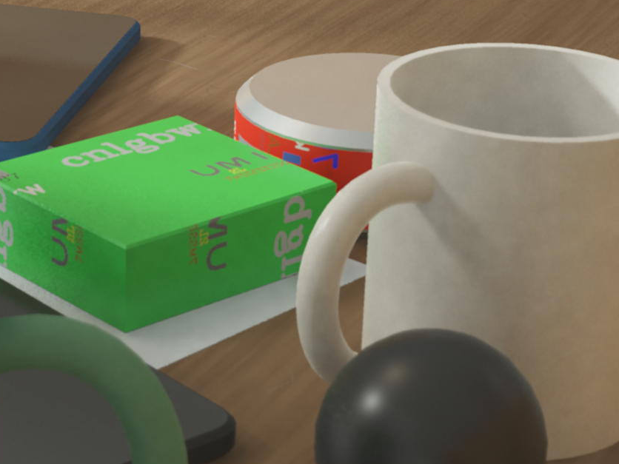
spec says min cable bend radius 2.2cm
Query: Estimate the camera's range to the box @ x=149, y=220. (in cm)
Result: 57.5cm
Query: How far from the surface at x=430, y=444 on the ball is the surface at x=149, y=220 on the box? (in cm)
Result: 16.1cm
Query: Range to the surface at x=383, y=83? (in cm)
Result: 51.4cm
